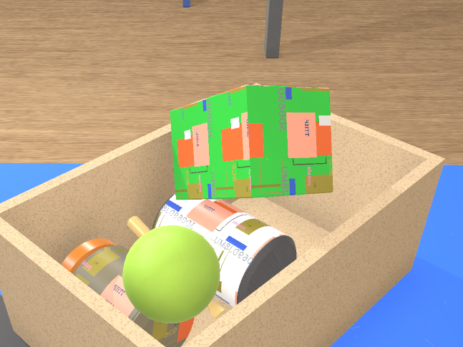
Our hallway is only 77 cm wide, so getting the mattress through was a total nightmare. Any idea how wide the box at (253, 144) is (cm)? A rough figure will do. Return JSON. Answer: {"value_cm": 7}
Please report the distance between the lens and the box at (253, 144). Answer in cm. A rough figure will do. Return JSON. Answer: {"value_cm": 40}
